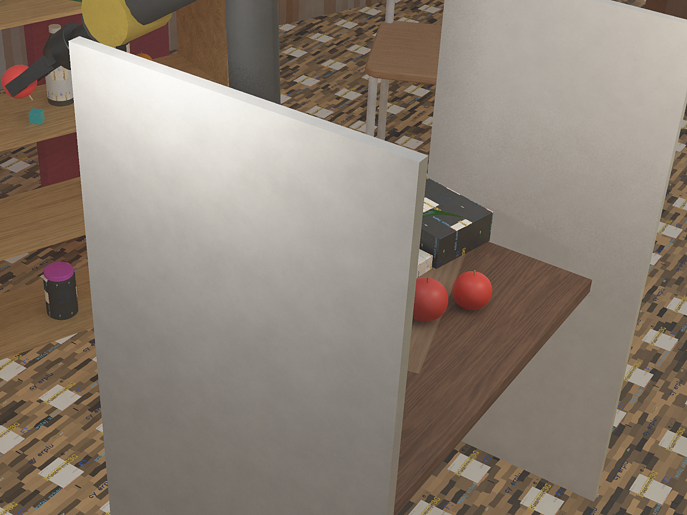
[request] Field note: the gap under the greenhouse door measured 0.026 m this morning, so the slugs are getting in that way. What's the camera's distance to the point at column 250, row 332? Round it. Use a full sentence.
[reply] The z-distance from the camera to the point at column 250, row 332 is 1.6 m.
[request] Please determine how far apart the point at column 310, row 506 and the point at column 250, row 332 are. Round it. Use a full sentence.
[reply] Taking depth into account, the point at column 310, row 506 and the point at column 250, row 332 are 0.3 m apart.
